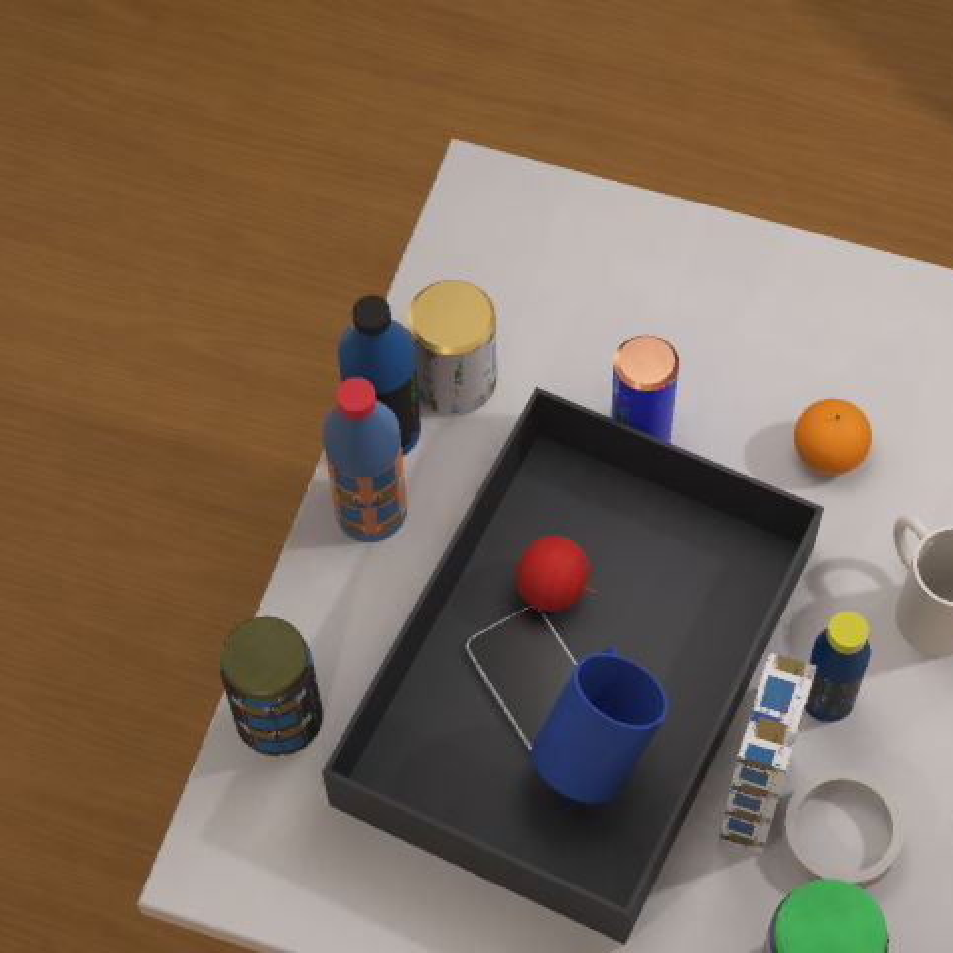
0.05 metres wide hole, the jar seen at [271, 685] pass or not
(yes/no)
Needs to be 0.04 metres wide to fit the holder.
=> no
